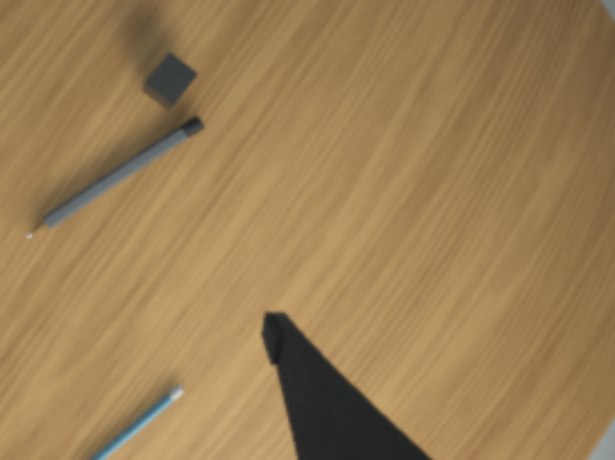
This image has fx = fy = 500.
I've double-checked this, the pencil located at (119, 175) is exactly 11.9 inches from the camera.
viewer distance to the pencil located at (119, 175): 11.9 inches.
